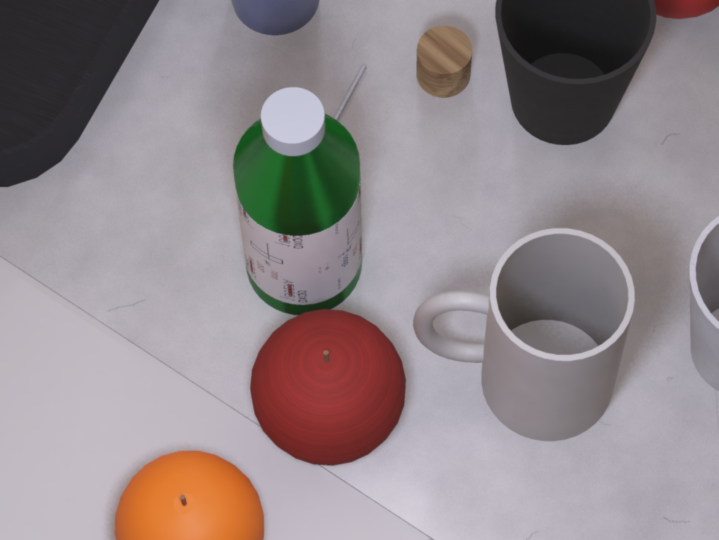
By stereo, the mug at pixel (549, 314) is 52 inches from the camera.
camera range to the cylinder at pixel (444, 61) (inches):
53.9
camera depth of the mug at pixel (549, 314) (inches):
52
